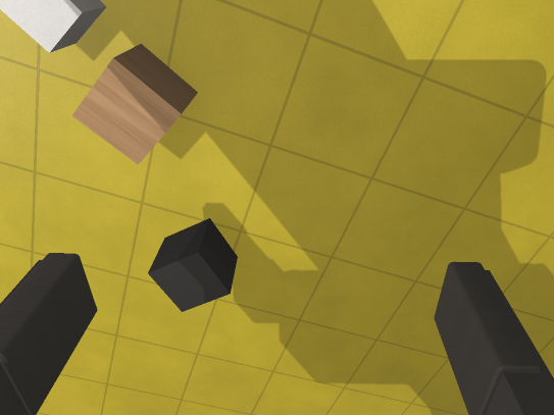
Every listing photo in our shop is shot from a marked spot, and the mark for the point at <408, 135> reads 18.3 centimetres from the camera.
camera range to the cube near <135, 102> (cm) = 15
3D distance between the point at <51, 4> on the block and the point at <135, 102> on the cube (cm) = 4.2
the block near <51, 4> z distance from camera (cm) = 14.2
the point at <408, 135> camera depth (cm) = 18.3
